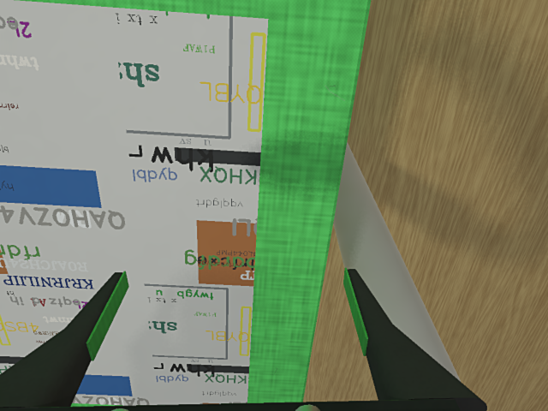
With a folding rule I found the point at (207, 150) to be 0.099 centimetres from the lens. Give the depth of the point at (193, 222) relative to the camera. 24.4 centimetres
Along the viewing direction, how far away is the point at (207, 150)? That 0.099 centimetres doesn't fit this picture. I'd estimate 22.1 centimetres.
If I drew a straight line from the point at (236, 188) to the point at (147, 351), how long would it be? 15.4 centimetres
